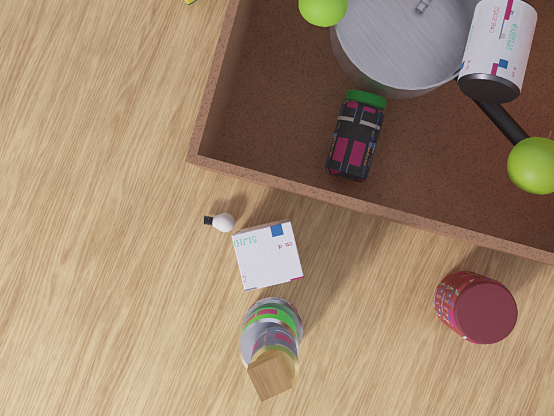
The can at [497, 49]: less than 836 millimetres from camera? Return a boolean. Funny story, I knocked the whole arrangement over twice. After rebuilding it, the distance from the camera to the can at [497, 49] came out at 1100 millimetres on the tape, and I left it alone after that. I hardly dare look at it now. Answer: false
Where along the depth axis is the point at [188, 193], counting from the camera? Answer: 1342 millimetres
